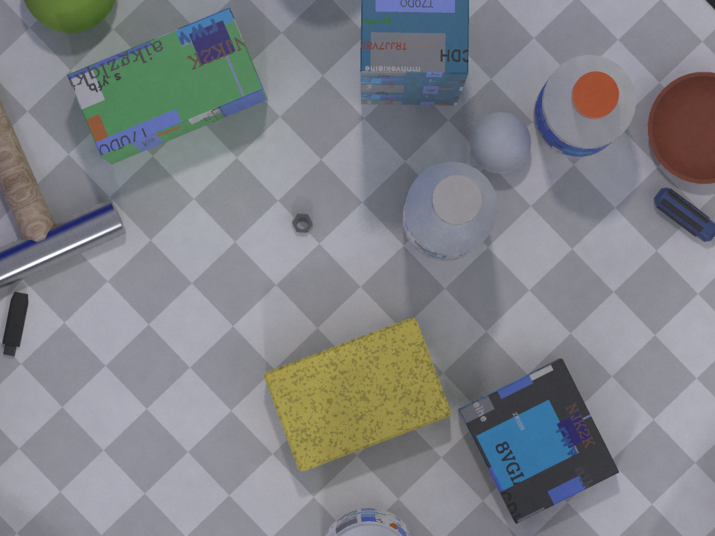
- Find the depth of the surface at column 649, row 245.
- 1.7 m
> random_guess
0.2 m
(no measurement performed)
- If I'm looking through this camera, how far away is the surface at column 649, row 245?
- 1.7 m
